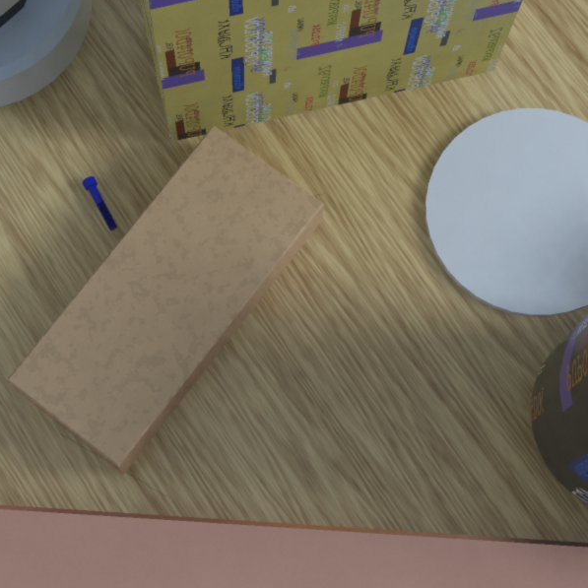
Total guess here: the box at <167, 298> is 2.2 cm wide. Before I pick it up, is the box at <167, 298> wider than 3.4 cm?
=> Yep
